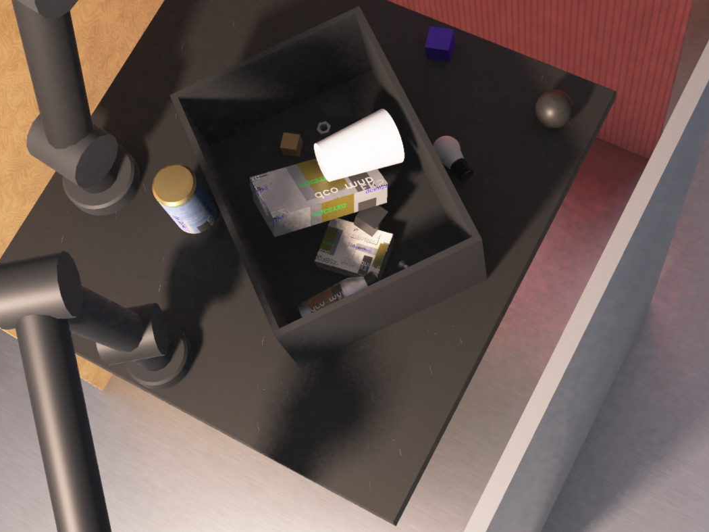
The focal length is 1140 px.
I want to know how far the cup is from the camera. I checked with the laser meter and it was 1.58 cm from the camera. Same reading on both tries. I think there's been a mix-up: it looks like 1.58m, not 1.58 cm.
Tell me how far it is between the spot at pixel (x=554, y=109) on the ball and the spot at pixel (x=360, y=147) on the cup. The distance is about 0.3m.
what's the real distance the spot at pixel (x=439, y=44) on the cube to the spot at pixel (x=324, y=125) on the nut Just about 0.22m.
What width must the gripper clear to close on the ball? About 0.05m.
